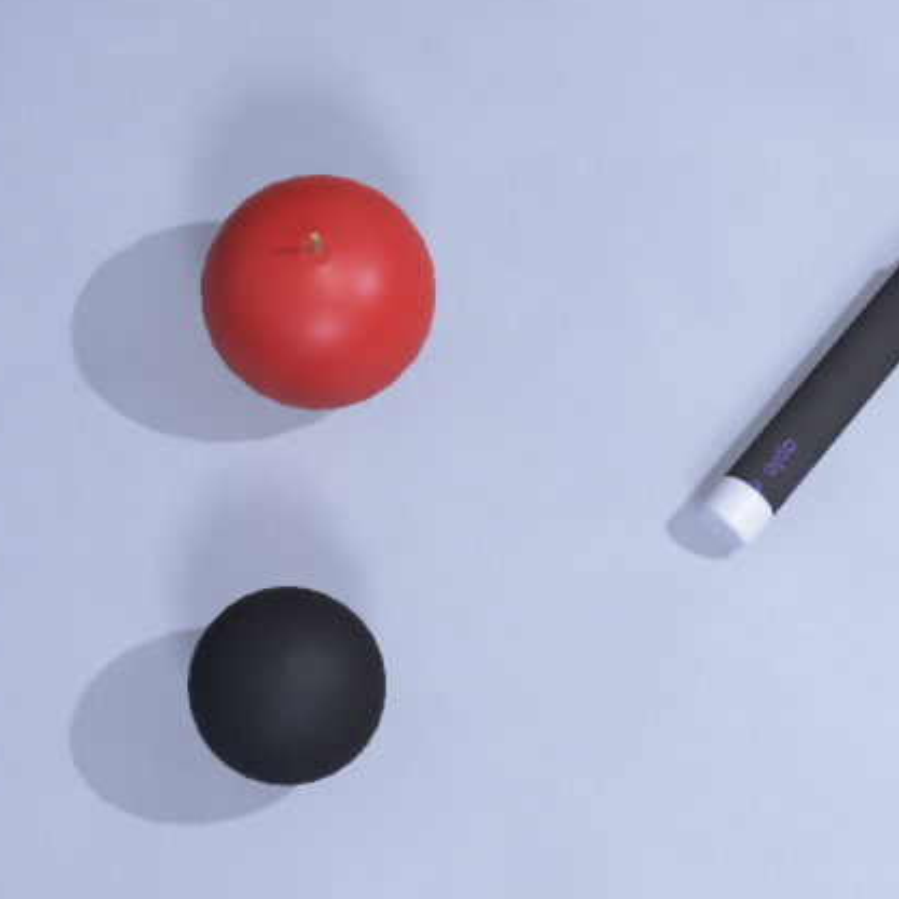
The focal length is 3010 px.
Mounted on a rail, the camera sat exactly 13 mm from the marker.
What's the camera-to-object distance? About 901 mm, going by the photo. Is 13 mm a typo?
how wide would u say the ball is 55 mm
